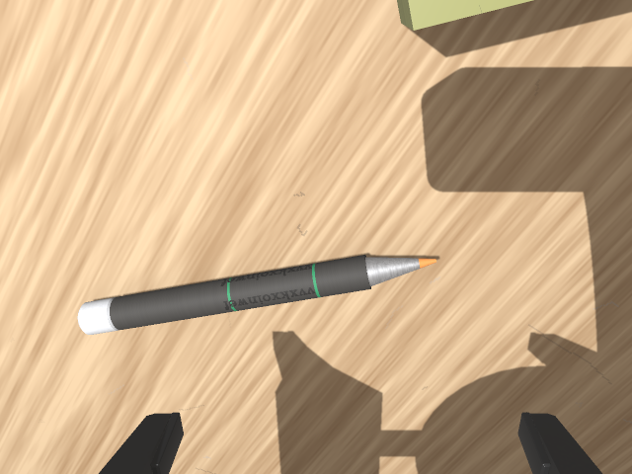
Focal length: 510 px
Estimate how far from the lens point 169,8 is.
roughly 14.3 cm
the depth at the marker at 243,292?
roughly 16.6 cm
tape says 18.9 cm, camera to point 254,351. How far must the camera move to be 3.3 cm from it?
15.6 cm
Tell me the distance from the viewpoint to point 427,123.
roughly 14.9 cm
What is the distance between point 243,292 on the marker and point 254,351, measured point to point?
roughly 3.3 cm
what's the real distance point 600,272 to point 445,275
roughly 5.1 cm
